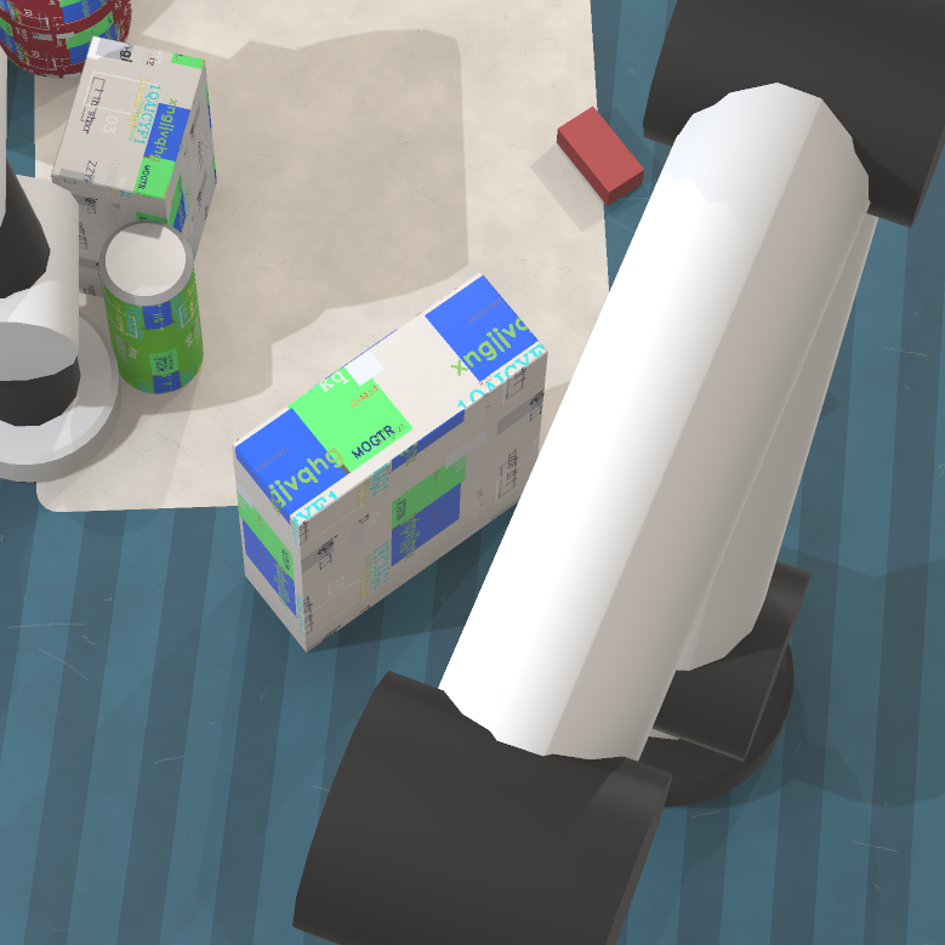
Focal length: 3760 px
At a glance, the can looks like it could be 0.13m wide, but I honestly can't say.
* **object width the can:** 0.05m
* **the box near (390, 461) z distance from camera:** 1.98m
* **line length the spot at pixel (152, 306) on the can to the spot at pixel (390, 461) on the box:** 0.2m
